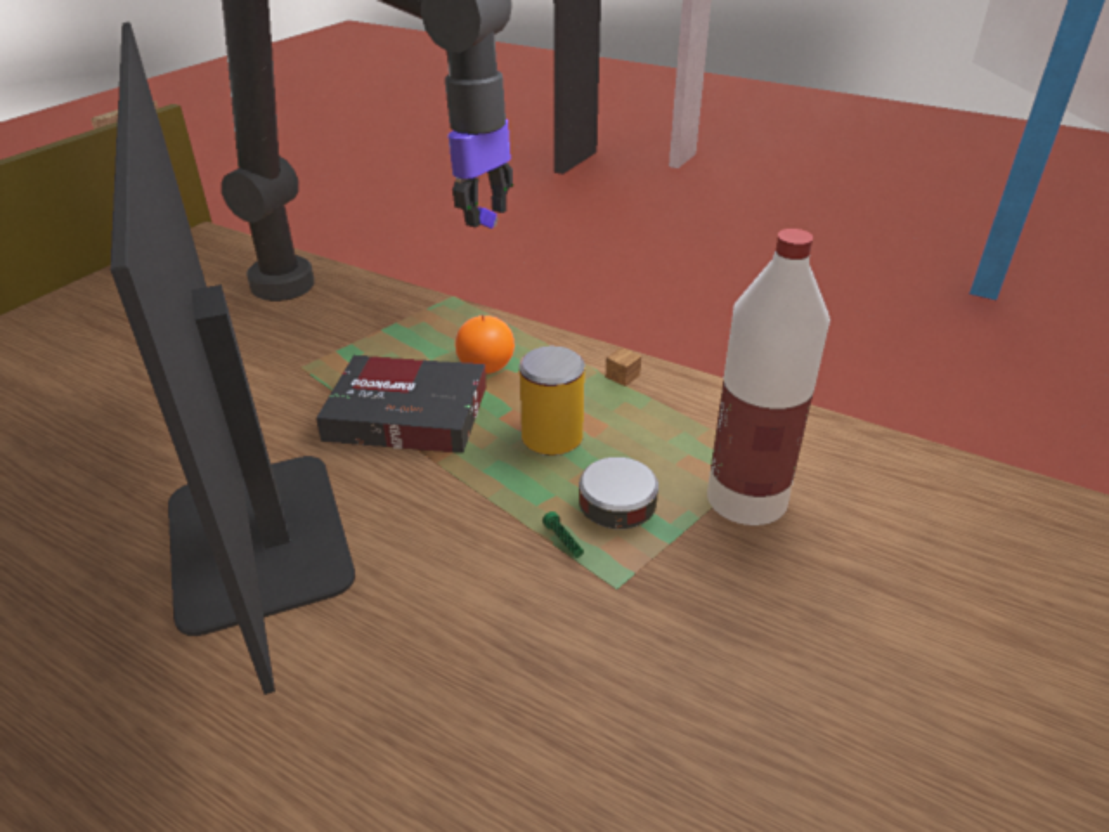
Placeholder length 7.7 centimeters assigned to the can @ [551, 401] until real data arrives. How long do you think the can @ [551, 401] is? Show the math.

Distance ≈ 95.7 cm
Endpoints: (551, 347), (551, 455)
Apparent size = 455 − 347 = 108 px
Focal length ≈ 830 px
True size = distance × apparent size / focal length = 95.7 × 108 / 830 = 12.5 cm
